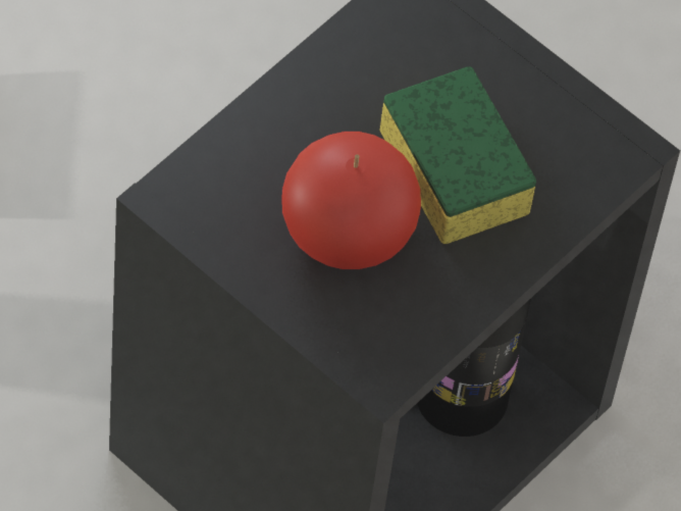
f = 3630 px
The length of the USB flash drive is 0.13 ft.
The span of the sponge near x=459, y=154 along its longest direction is 0.3 ft.
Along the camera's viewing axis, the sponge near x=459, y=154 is 6.8 ft out.
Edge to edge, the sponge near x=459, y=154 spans 0.2 ft.
